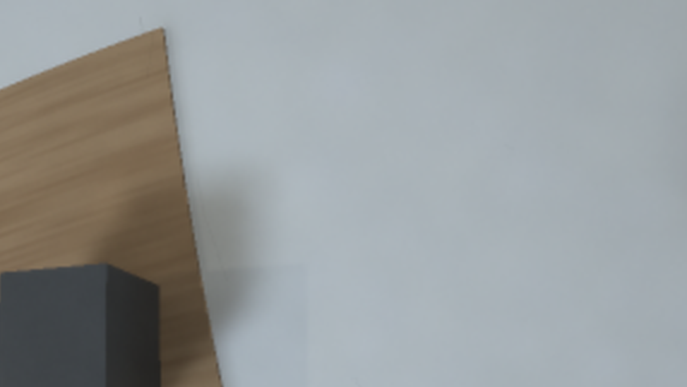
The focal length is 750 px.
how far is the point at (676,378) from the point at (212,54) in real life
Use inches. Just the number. 7.4
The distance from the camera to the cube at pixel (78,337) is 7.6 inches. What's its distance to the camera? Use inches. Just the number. 7.6
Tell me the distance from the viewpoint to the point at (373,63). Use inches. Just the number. 9.6
